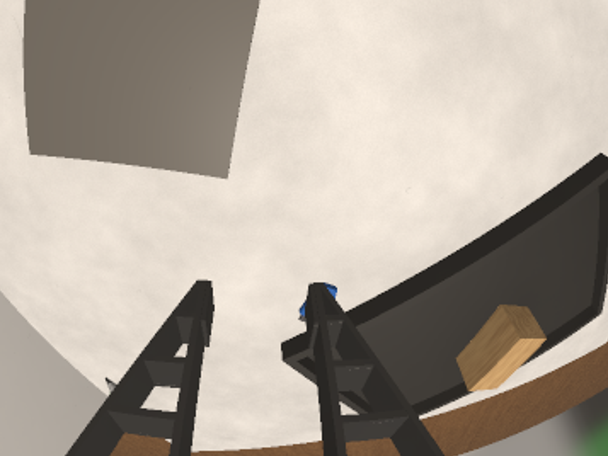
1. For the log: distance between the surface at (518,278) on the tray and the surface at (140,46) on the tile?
Just about 272 mm.
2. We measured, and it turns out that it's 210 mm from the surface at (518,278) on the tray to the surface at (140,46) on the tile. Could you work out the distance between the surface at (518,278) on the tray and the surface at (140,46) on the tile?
You said it's 210 mm.
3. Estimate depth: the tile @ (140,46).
That's 89 mm.
